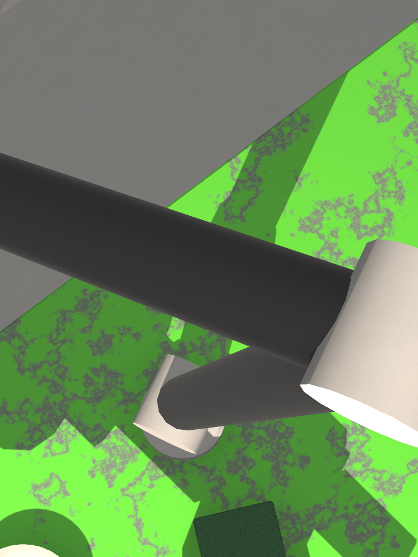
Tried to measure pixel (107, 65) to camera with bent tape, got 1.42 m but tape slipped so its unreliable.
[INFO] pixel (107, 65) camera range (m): 1.9
